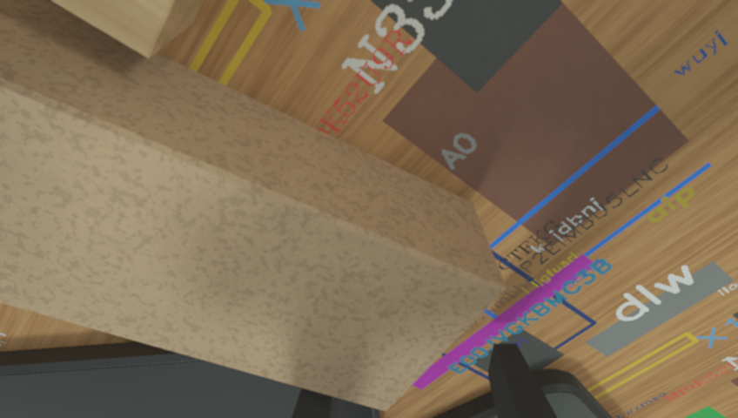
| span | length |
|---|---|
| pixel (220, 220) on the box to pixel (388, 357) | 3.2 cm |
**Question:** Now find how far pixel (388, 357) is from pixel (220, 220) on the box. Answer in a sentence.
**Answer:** It comes to 3.2 cm.

